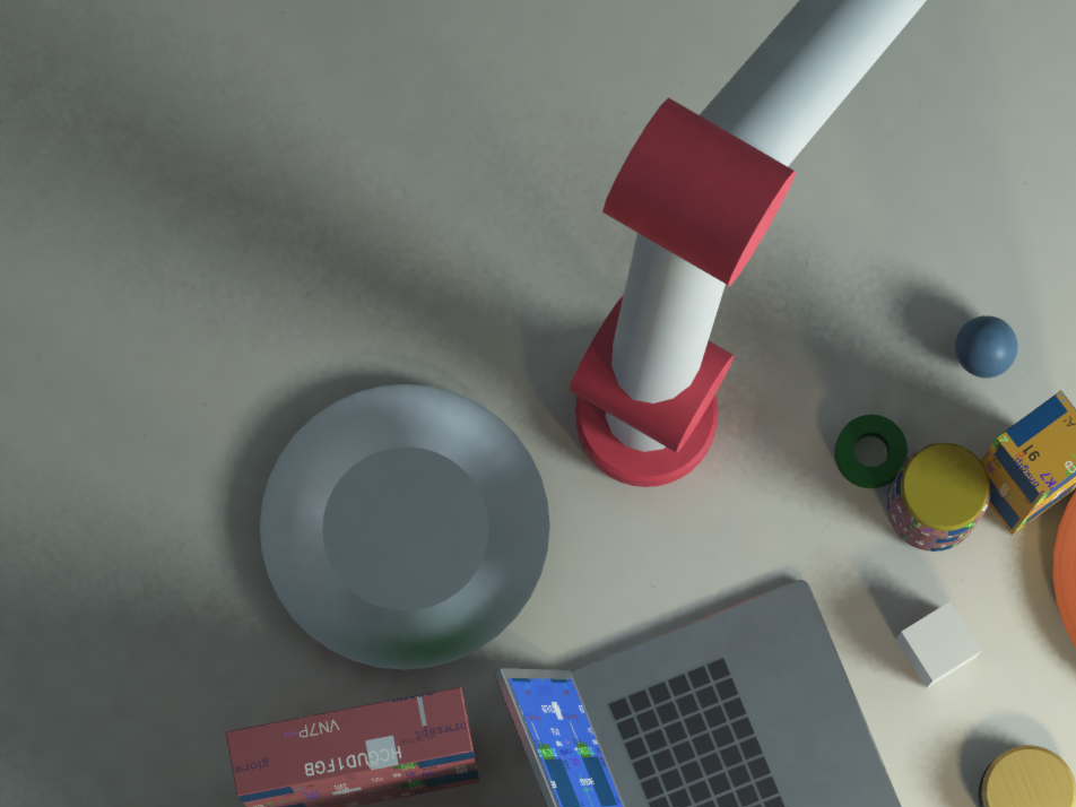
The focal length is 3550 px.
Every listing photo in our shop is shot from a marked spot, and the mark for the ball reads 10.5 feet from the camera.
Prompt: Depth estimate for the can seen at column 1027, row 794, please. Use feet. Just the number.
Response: 10.3

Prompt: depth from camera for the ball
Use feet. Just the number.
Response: 10.5

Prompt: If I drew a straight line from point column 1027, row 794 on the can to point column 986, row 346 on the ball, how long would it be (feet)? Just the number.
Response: 1.3

